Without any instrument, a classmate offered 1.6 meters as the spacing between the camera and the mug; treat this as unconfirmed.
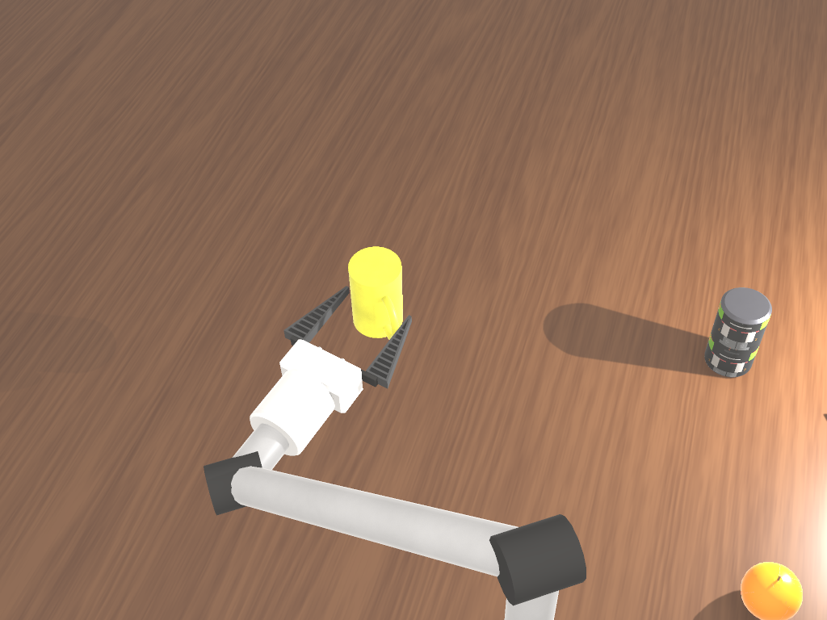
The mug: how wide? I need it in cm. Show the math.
Depth ≈ 123.2 cm
Edge pixels: (350, 294), (401, 292)
Size in the image = √((401 − 350)² + (294 − 292)²) = 51 px
Focal length ≈ 970 px
Actual size = depth × size in the image ÷ focal length = 123.2 × 51 ÷ 970 = 6.5 cm
